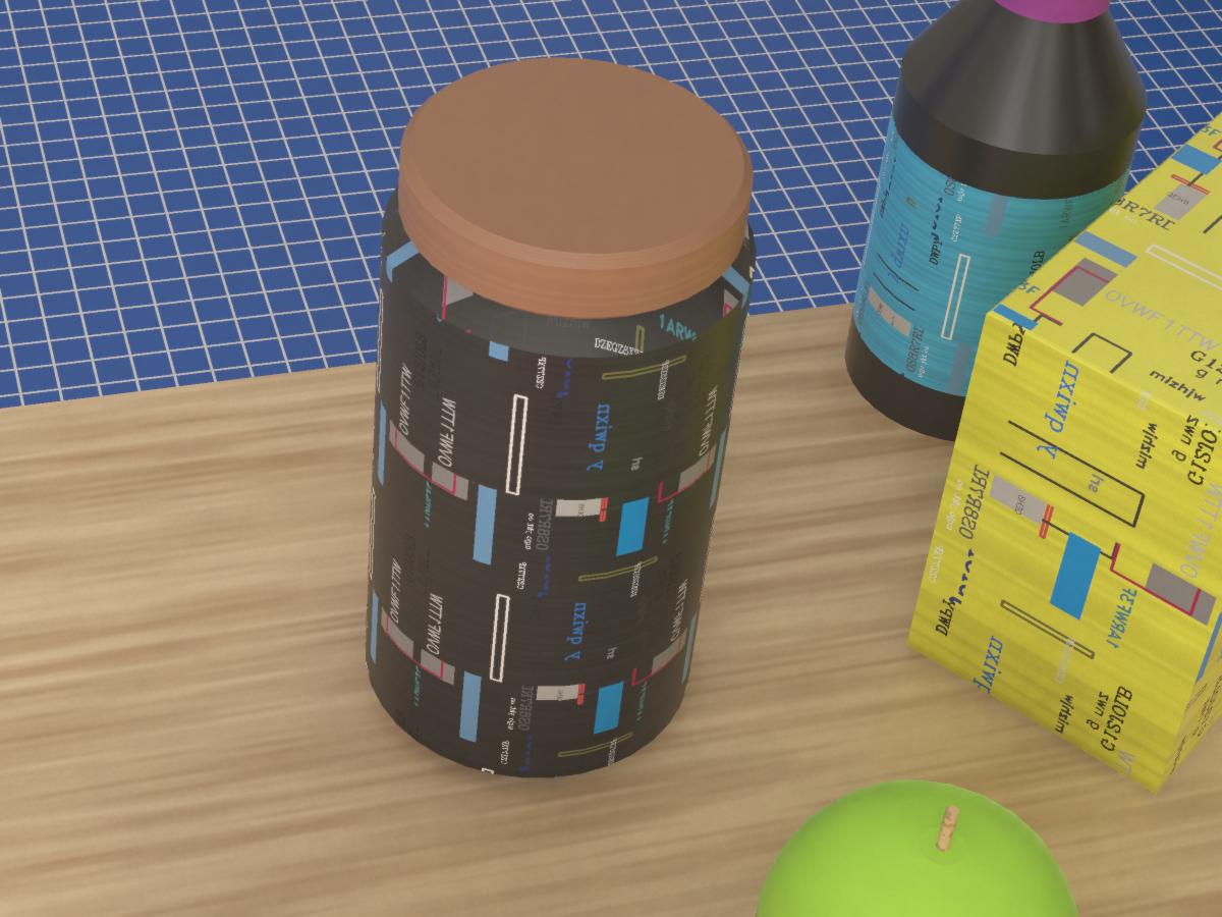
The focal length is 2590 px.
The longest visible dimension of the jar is 151 millimeters.
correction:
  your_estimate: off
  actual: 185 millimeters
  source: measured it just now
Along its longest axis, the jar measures 185 millimeters.
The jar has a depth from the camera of 586 millimeters.
